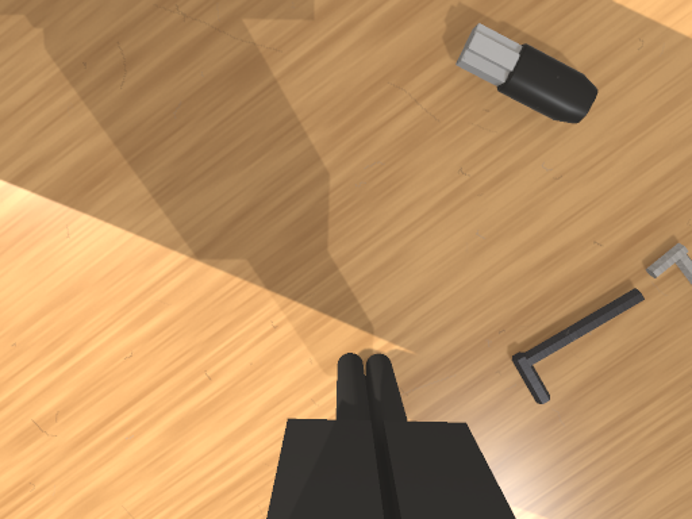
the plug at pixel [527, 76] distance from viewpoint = 6 in
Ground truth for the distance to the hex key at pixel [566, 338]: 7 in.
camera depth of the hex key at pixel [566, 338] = 7 in
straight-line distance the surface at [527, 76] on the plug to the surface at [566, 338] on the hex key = 3 in
